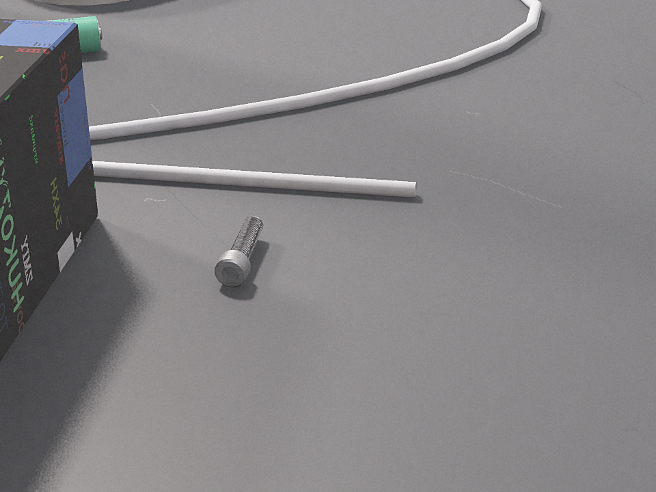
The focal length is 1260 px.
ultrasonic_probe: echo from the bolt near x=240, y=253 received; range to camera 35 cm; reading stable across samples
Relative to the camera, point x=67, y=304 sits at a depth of 34 cm.
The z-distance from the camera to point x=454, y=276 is 36 cm.
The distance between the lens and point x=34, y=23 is 36 cm.
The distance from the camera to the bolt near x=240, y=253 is 35 cm.
